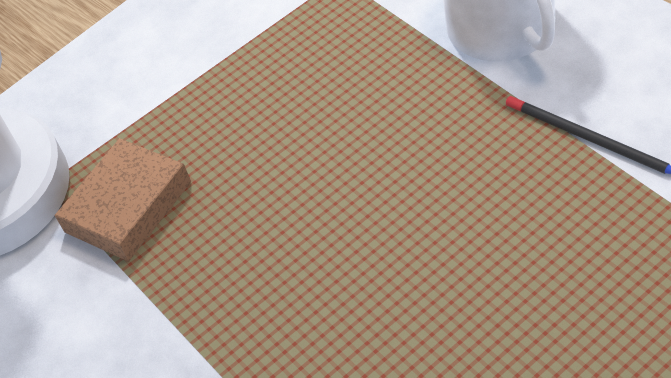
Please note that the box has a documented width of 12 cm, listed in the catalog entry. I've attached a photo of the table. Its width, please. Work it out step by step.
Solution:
Real size ≈ 12.0 cm (from the question)
So the width is 12.0 cm.
